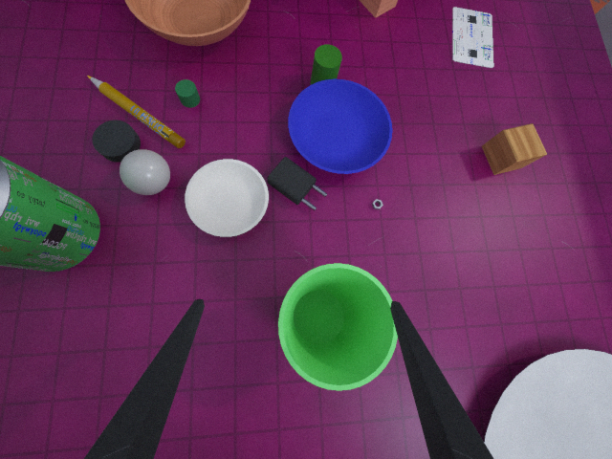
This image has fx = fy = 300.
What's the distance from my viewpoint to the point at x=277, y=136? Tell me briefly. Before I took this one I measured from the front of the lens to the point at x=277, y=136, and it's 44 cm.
You said it's 44 cm.
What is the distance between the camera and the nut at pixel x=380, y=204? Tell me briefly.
42.7 cm from the camera.
